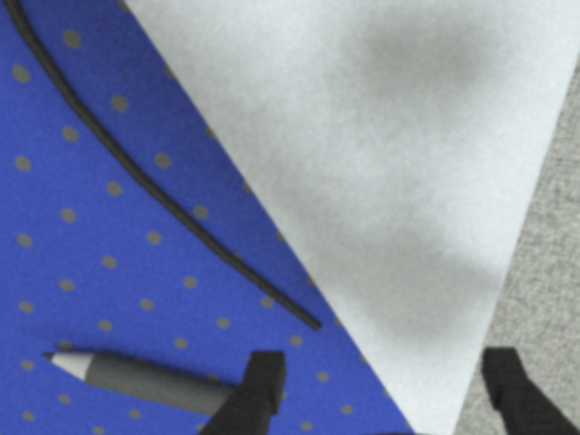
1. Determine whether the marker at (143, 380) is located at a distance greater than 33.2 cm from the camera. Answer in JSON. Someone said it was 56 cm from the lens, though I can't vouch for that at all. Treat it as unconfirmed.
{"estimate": false}
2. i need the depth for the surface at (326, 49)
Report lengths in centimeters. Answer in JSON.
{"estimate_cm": 20.9}
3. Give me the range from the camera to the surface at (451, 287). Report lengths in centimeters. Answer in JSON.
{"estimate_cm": 23.9}
